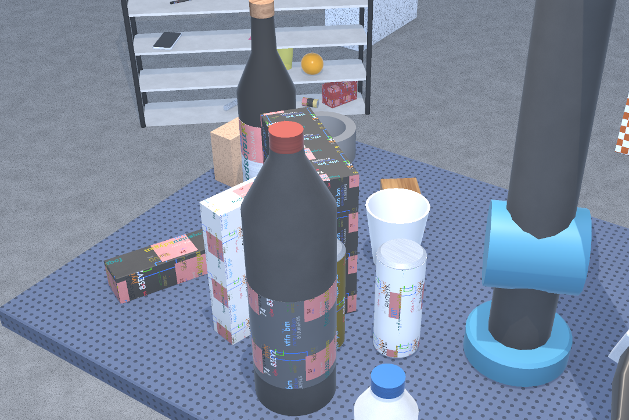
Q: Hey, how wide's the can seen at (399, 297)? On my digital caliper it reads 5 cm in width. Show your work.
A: Physical size = 5.0 cm (from the question)
There's nothing to calculate: the width is 5.0 cm.
